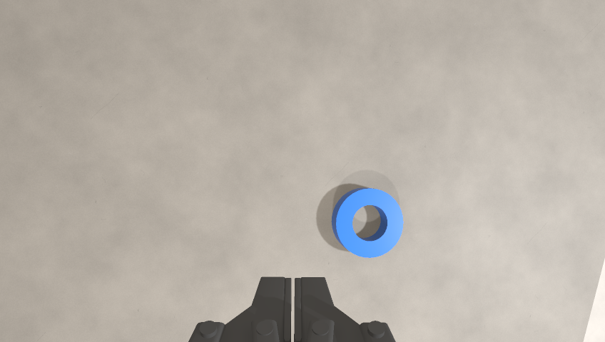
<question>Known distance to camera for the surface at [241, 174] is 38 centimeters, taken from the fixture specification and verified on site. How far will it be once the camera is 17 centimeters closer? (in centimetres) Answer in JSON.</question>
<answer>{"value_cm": 21}</answer>
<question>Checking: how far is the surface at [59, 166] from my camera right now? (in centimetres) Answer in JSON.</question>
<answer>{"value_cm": 35.9}</answer>
